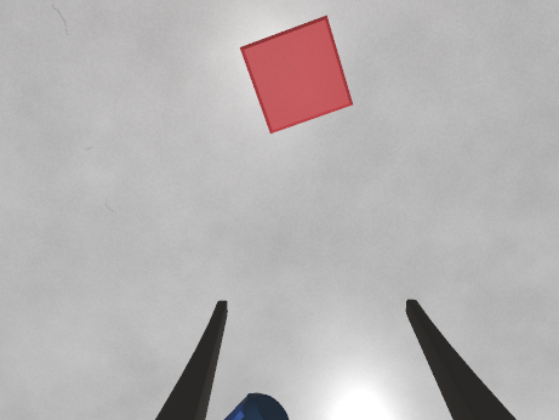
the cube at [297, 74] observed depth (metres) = 0.13
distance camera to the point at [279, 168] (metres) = 0.17
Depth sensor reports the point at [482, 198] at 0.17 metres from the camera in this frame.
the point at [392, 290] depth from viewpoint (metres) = 0.18
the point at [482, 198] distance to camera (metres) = 0.17
